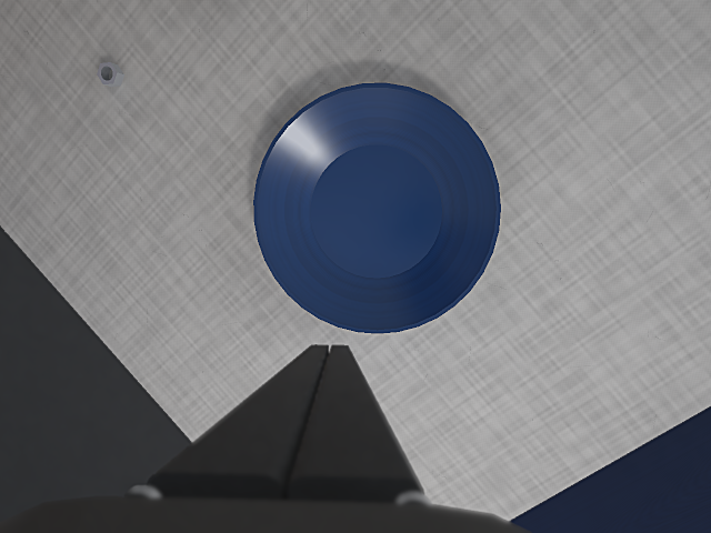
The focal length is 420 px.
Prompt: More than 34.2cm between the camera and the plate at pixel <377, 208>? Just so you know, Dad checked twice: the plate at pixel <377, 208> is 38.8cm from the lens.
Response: yes

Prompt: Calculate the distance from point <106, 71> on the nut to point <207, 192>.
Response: It comes to 15.1cm.

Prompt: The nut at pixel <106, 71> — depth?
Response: 41.1cm from the camera.

